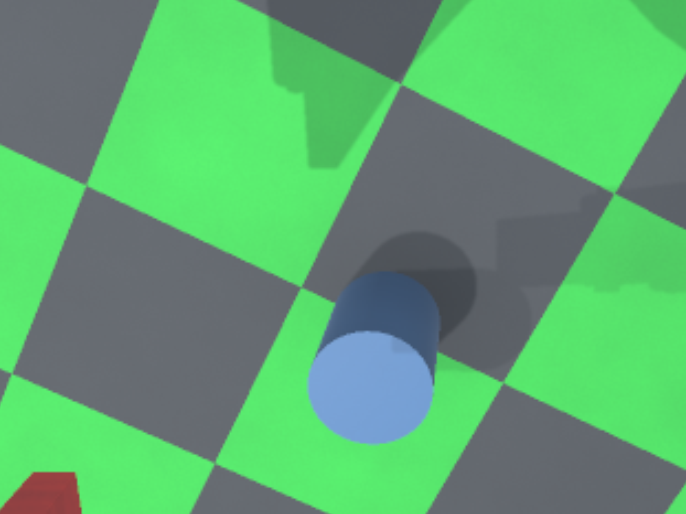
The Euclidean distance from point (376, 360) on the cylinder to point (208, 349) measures 6.3 centimeters.
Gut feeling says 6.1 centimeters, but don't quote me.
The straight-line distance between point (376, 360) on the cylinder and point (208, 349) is 6.3 centimeters.
